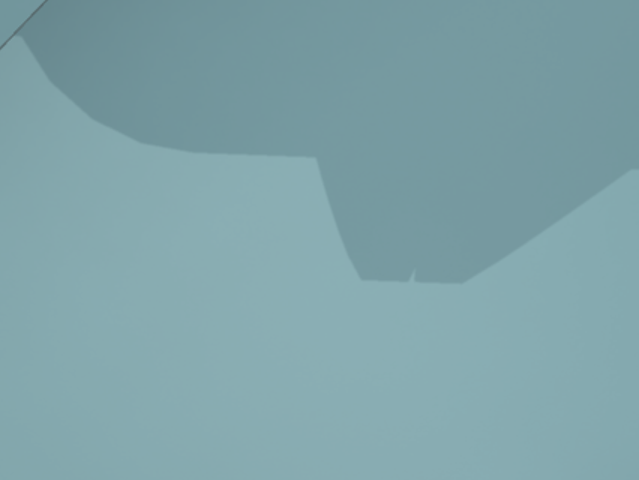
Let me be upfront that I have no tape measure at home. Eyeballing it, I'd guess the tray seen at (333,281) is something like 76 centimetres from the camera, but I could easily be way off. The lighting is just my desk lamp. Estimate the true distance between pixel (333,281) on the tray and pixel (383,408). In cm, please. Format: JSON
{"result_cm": 2.8}
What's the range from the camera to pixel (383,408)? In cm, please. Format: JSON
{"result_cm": 16}
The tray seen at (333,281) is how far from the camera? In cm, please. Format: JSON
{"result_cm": 14.7}
